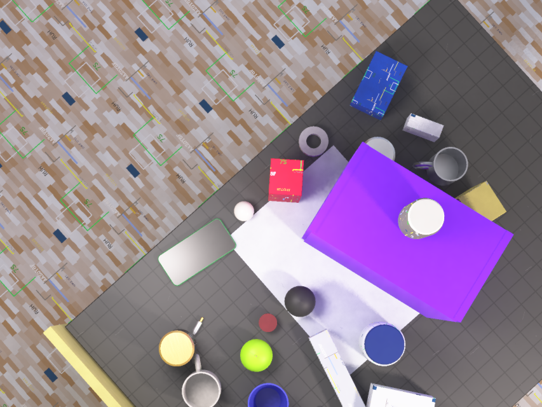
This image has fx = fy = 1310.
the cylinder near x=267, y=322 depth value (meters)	2.79
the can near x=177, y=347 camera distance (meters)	2.7
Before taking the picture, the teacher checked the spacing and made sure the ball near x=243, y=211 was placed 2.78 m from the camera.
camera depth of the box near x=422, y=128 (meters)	2.76
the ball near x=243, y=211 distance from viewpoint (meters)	2.78
